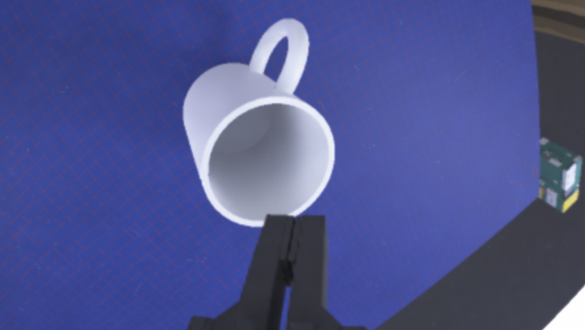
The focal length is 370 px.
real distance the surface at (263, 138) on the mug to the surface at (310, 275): 17 centimeters
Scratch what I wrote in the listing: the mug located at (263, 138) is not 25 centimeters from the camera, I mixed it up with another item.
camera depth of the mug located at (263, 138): 27.3 centimeters
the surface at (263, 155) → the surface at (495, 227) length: 37 centimeters
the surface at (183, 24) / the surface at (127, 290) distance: 21.3 centimeters
